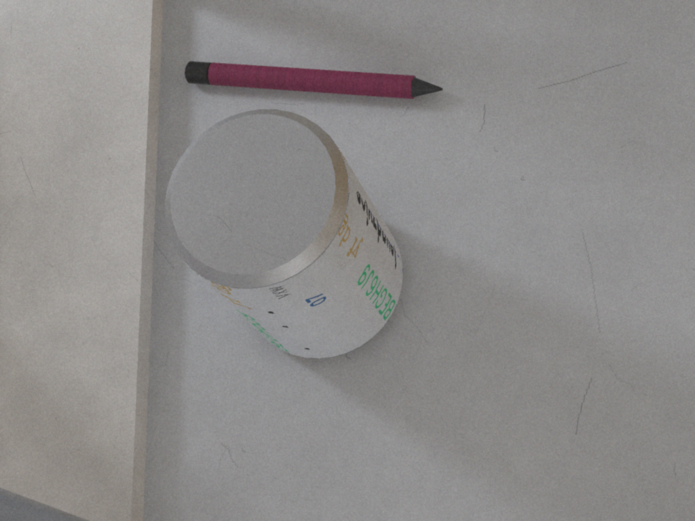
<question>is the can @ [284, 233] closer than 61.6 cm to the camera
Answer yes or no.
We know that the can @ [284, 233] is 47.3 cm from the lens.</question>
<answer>Yes.</answer>
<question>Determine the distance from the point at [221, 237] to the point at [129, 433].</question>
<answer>12.1 cm.</answer>
